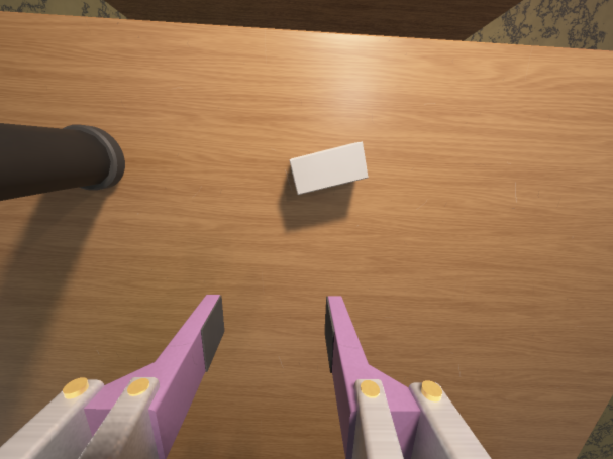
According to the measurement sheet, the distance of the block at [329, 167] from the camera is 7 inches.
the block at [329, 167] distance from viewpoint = 7 inches.
